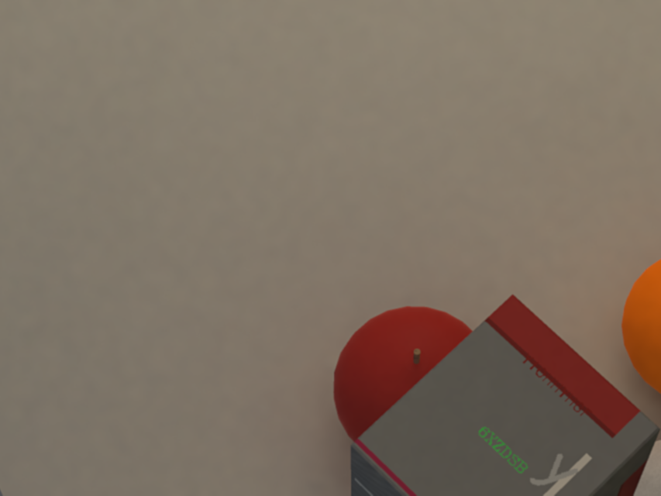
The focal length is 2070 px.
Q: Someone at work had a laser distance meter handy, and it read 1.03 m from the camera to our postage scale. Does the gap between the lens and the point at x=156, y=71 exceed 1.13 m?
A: No
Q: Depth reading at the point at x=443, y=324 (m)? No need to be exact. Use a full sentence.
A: The camera is separated from the point at x=443, y=324 by 0.82 m.
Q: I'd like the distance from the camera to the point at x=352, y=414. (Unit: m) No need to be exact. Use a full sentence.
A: Measured from the camera, the point at x=352, y=414 is 0.81 m away.
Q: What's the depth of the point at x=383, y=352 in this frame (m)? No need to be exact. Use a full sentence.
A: Relative to the camera, the point at x=383, y=352 sits at a depth of 0.81 m.
